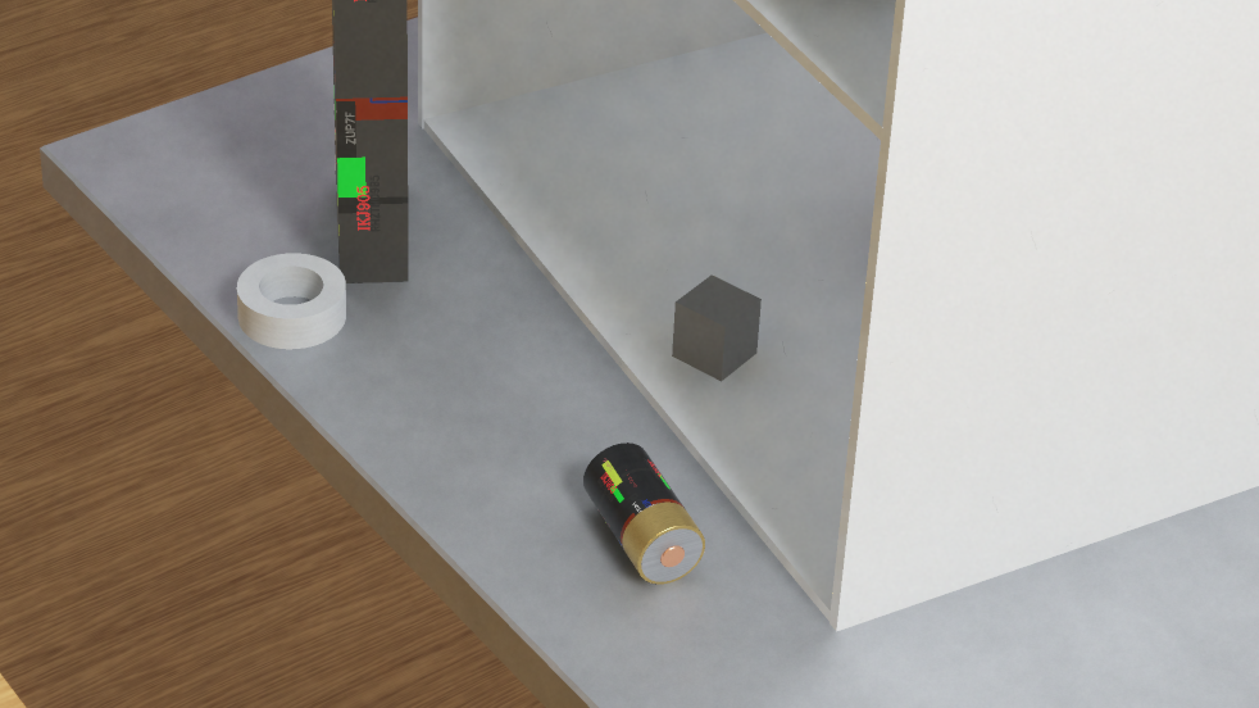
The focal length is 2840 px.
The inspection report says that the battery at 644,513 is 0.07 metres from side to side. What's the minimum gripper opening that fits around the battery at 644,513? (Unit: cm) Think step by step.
Actual size = 7.0 cm (from the question)
Answer: 7.0 cm
